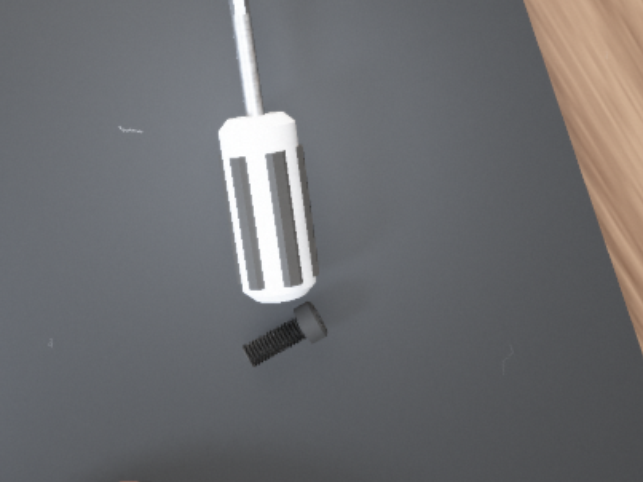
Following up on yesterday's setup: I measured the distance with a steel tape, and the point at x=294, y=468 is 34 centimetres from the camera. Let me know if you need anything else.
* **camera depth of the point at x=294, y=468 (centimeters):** 34
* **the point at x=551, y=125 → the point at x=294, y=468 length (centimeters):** 18.6
